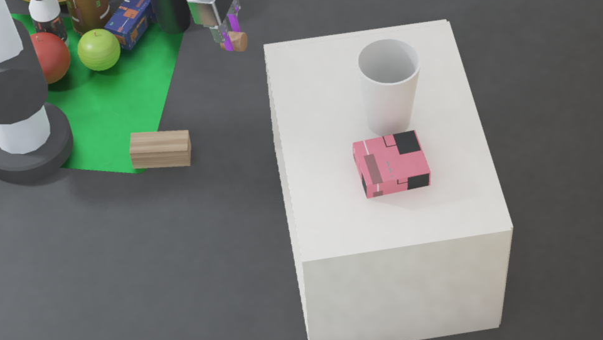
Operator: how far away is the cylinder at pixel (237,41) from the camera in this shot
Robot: 1.95 metres
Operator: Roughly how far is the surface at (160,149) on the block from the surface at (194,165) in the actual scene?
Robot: 0.06 metres
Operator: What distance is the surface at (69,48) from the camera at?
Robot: 2.1 metres
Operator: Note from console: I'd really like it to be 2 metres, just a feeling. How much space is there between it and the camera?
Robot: 2.1 metres
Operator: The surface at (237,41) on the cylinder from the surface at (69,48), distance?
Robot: 0.32 metres
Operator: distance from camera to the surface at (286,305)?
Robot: 1.77 metres
